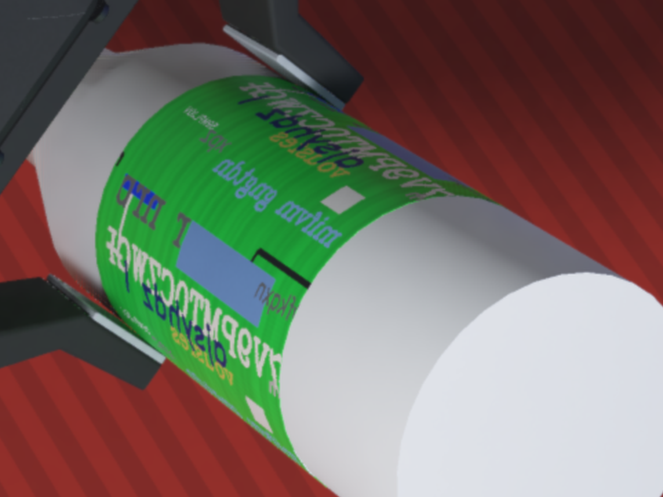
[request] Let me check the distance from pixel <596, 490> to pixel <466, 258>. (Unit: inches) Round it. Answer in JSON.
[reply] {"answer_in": 2}
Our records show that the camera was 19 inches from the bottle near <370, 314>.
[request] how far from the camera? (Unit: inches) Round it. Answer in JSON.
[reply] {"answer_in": 19}
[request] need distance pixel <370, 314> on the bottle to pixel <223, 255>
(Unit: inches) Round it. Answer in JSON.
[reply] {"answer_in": 2}
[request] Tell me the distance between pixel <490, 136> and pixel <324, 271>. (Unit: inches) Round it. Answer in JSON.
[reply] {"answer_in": 10}
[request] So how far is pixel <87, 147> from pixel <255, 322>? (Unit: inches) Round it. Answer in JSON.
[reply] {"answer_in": 3}
